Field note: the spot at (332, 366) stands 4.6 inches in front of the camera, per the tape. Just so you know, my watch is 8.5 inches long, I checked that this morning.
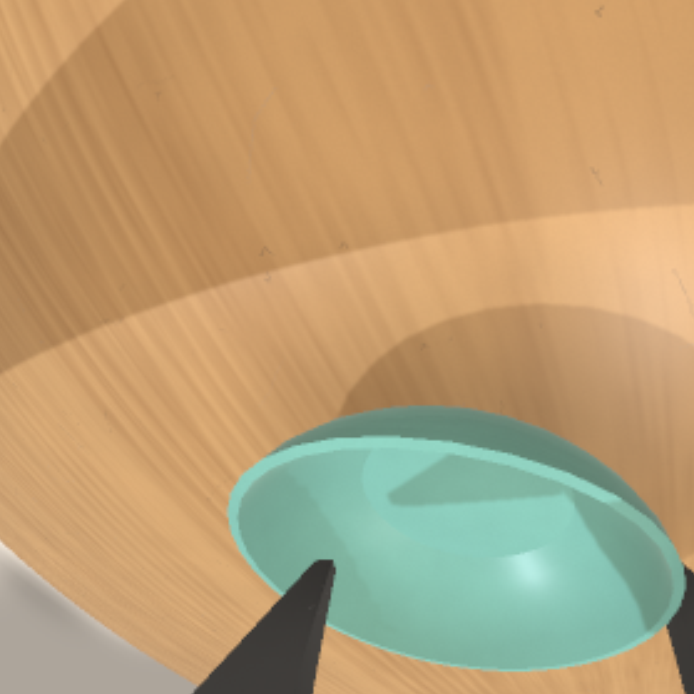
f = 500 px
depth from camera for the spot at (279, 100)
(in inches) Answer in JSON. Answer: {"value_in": 3.3}
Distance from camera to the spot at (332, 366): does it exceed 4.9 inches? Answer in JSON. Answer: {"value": false}
